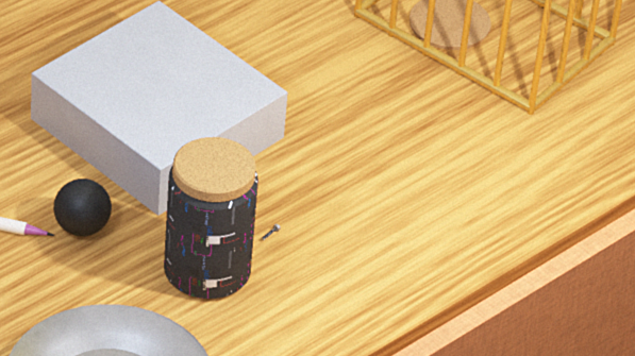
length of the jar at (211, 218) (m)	0.16
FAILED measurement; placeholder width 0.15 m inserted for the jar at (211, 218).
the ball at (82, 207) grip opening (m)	0.06
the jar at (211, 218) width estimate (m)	0.08
